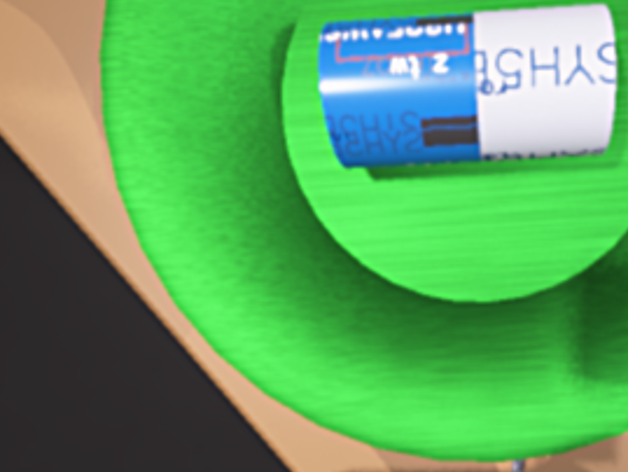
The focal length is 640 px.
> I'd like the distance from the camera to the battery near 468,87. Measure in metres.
0.109 metres.
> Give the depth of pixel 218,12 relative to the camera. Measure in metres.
0.142 metres.
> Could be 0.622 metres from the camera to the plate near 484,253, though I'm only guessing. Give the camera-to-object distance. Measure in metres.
0.132 metres.
